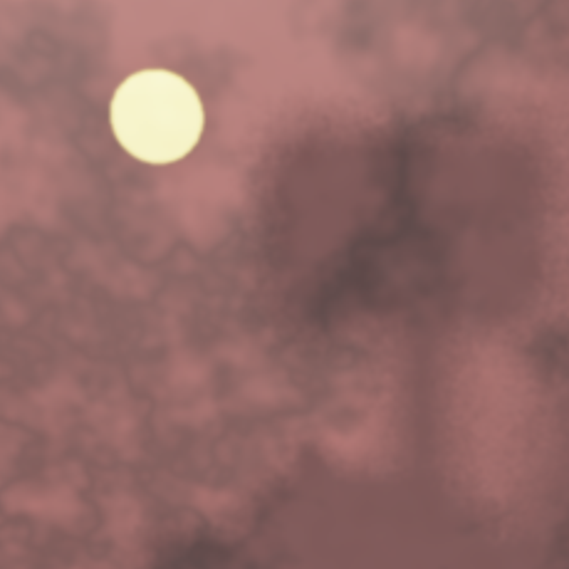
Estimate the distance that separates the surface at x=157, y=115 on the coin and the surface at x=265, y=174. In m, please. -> 0.027
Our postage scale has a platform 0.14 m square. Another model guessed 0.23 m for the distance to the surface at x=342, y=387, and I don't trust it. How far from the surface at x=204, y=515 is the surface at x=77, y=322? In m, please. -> 0.063
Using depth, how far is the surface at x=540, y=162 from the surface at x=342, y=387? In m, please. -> 0.069
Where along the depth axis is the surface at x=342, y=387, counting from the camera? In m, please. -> 0.217
